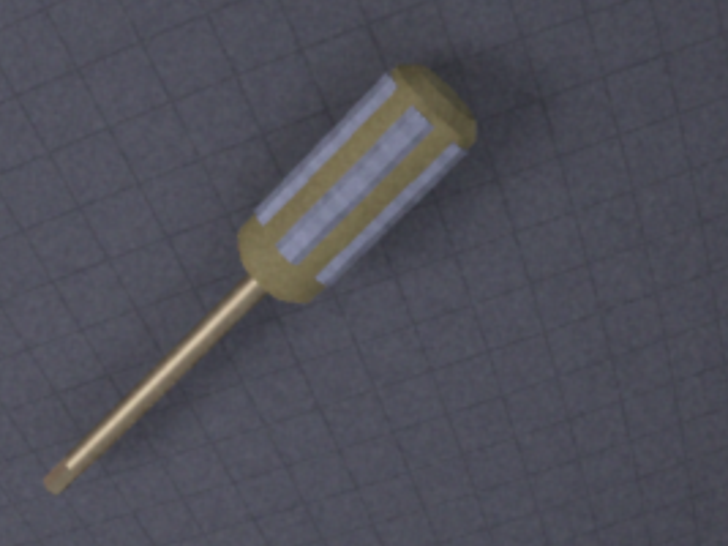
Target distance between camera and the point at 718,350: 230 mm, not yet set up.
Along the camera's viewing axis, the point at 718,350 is 271 mm out.
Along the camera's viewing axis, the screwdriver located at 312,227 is 215 mm out.
